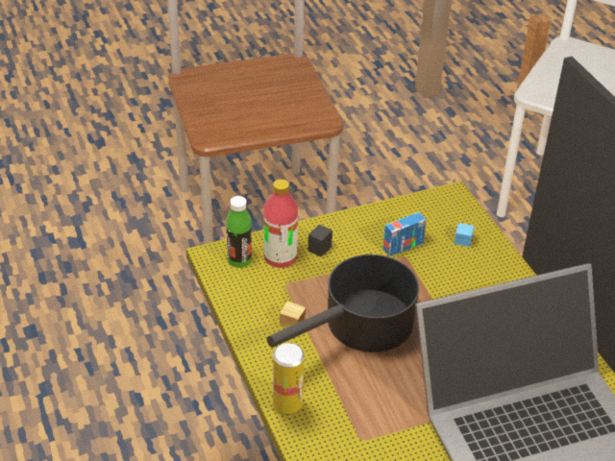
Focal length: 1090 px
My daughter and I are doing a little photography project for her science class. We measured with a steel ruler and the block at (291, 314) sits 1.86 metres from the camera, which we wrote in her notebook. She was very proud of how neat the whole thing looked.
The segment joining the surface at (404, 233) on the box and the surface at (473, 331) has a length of 0.33 metres.
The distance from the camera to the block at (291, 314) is 1.86 metres.
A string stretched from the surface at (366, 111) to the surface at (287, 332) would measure 1.93 metres.
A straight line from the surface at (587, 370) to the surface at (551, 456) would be 0.19 metres long.
